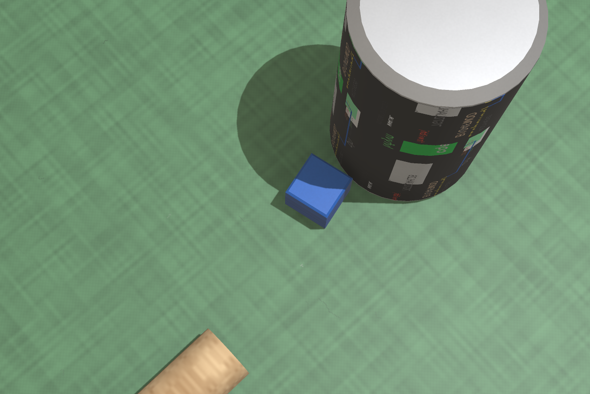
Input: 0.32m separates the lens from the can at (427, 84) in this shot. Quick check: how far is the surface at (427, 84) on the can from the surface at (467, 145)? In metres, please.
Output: 0.062
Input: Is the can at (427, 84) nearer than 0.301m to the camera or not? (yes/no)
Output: no
